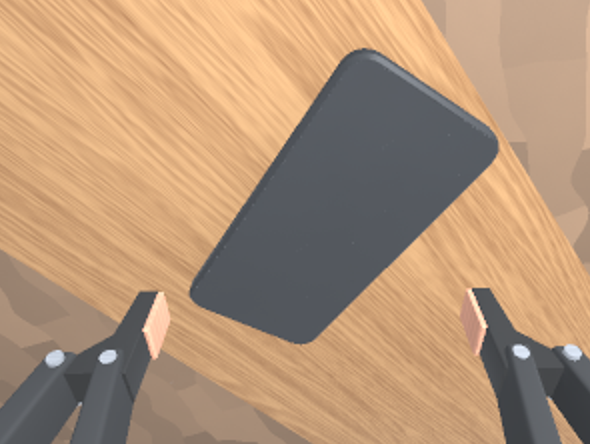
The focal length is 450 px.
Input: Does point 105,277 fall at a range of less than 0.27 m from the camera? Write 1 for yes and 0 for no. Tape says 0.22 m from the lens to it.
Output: 1
